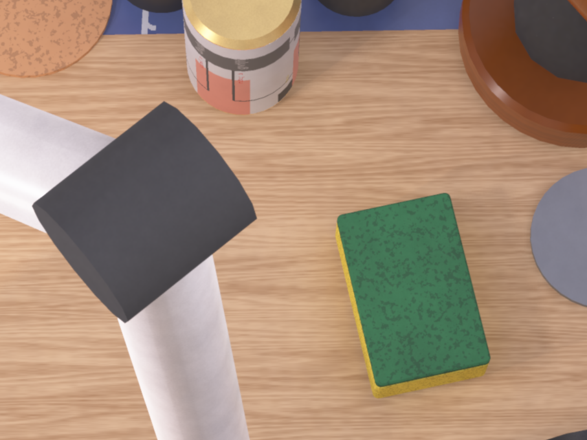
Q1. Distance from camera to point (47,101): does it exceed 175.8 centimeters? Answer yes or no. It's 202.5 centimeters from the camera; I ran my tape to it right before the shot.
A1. yes

